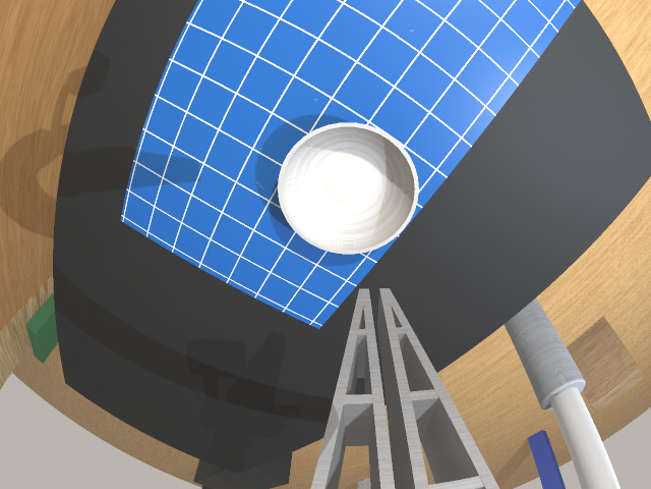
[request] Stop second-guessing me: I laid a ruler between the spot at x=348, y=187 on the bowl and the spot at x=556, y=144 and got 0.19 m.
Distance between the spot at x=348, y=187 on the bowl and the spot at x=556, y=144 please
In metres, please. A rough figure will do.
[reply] 0.19 m
